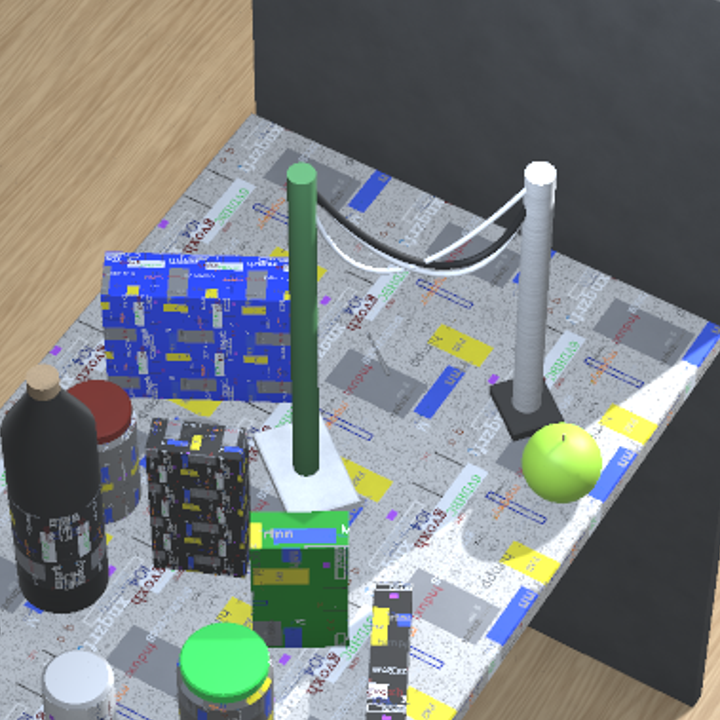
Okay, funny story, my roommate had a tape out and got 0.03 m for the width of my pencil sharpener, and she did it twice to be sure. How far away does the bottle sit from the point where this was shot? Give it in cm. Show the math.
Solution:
True size ≈ 8.6 cm
Opposite edges: (7, 493), (100, 484)
Size in the image = √((100 - 7)² + (493 - 484)²) = 93 px
Focal length ≈ 3650 px
Distance = focal length × true size / size in the image = 3650 × 8.6 / 93 = 337.5 cm
